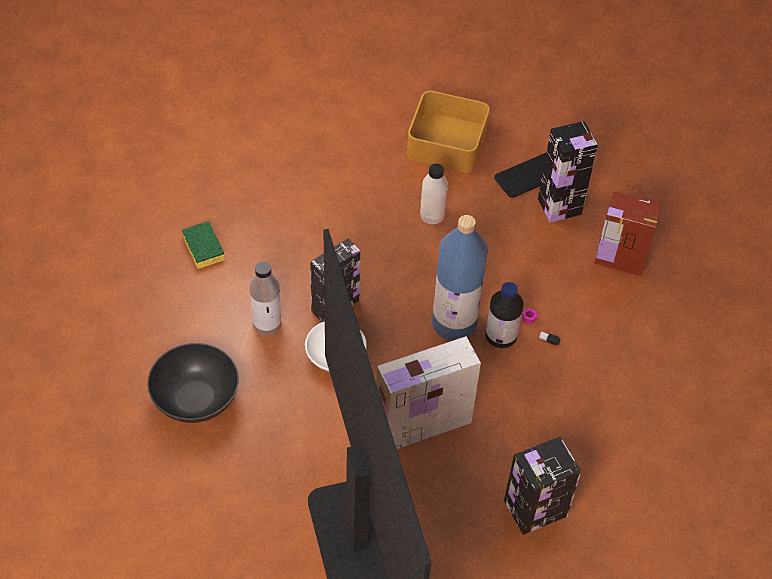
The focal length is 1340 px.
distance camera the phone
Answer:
2.83 meters
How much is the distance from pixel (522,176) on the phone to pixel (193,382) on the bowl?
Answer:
0.83 meters
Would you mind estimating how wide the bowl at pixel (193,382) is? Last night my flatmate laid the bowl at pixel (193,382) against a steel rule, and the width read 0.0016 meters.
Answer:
I think there's been a mix-up: it looks like 0.17 meters, not 0.0016 meters.
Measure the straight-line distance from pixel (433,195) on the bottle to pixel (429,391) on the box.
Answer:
0.52 meters
